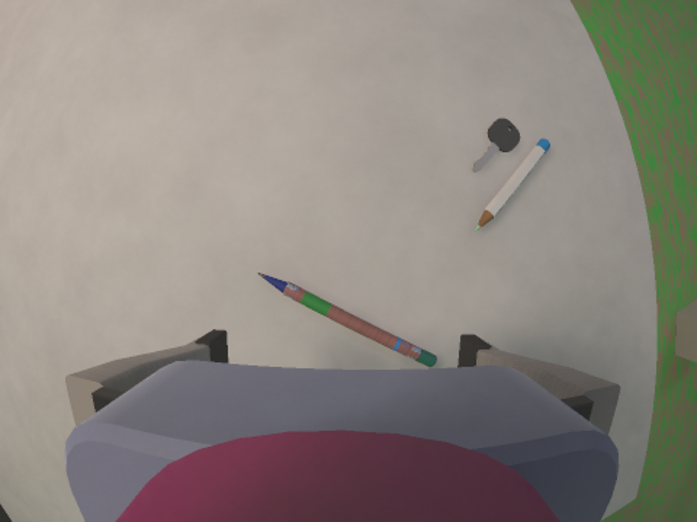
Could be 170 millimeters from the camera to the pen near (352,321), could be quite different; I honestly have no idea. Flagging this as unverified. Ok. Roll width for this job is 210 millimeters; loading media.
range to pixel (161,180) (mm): 232
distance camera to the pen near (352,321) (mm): 229
